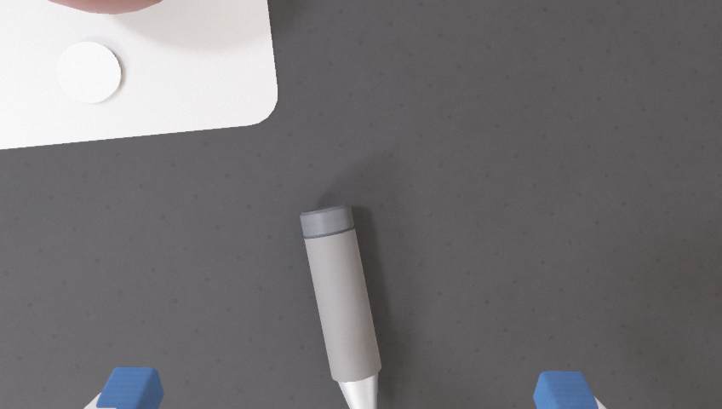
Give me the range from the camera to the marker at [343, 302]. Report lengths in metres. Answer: 0.161m
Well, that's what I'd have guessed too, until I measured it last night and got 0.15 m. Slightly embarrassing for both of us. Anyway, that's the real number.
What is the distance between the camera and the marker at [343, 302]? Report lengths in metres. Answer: 0.15m
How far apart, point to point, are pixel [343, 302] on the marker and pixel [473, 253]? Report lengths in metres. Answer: 0.052m
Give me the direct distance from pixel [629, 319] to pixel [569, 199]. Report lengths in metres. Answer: 0.051m
